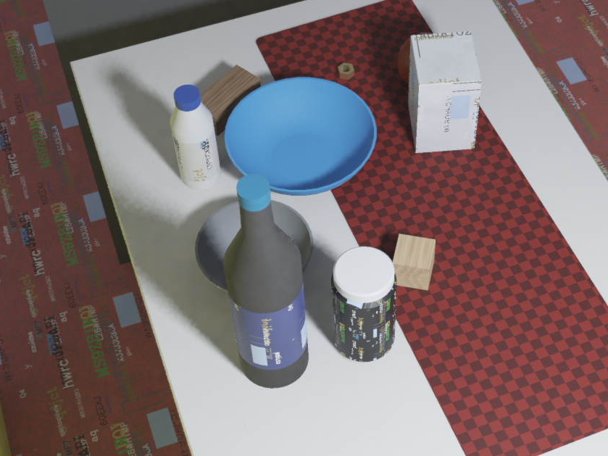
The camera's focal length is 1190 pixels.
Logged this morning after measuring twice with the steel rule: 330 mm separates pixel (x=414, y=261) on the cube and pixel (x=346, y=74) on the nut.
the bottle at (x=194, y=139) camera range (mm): 1383
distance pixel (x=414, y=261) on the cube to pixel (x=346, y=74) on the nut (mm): 330
